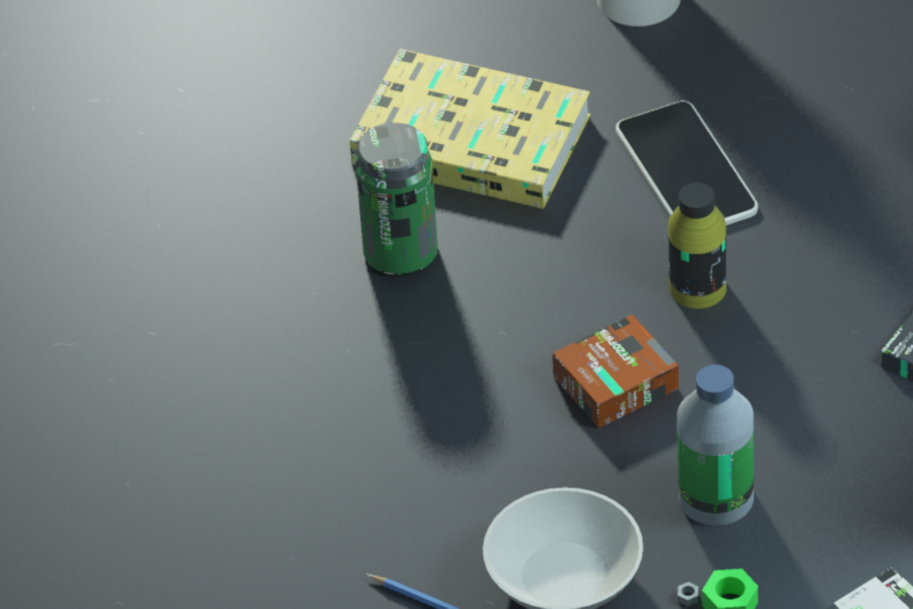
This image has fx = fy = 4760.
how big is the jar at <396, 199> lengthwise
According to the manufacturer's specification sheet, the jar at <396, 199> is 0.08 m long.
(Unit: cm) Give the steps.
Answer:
Actual size ≈ 8.0 cm (given)
There's nothing to calculate: the length is 8.0 cm.
